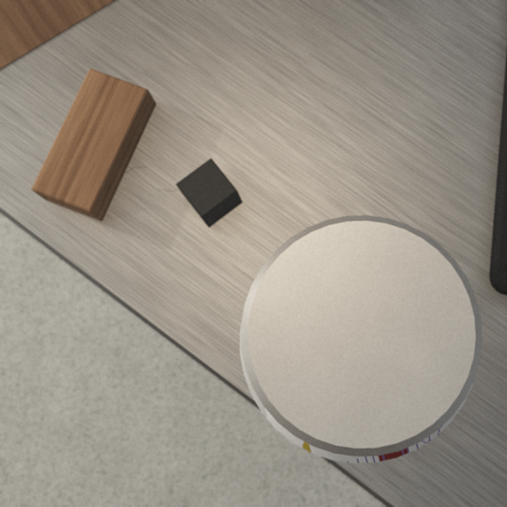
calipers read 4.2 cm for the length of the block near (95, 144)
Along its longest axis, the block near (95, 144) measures 4.2 cm.
